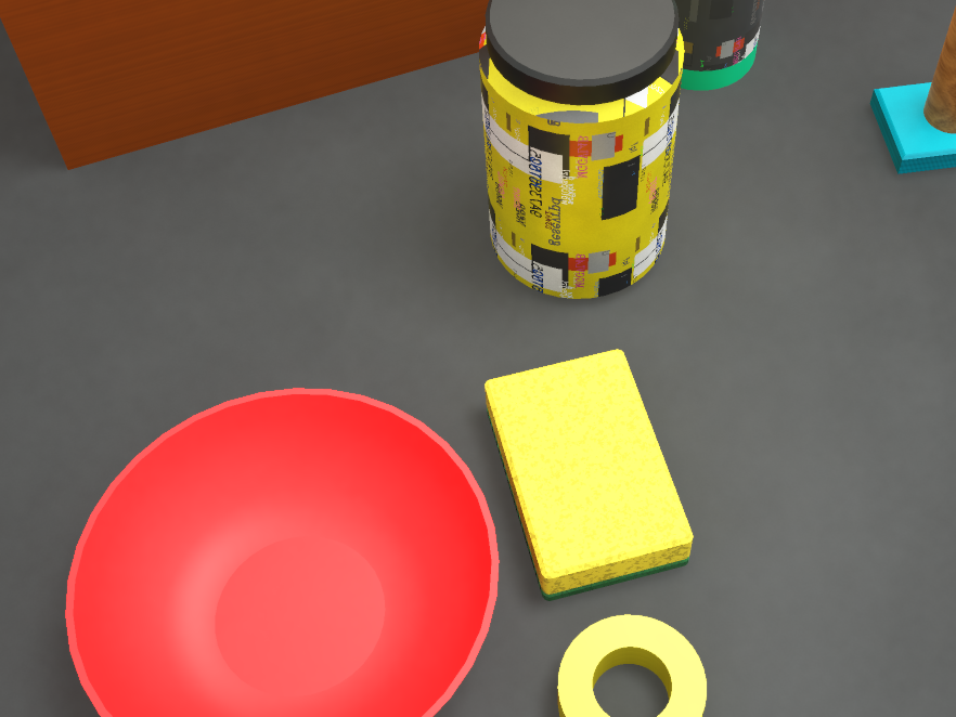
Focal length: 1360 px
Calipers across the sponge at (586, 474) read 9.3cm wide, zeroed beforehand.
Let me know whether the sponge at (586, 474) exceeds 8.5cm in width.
yes
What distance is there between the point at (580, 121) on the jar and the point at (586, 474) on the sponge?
Straight line: 20.7cm.
